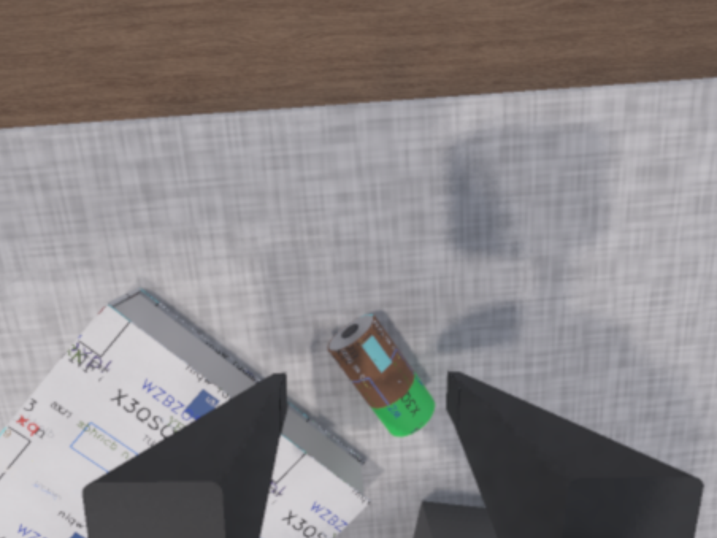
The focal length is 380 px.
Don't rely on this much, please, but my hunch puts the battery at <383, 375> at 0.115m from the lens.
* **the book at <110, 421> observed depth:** 0.153m
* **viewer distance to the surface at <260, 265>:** 0.17m
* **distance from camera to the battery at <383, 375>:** 0.158m
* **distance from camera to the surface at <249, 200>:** 0.164m
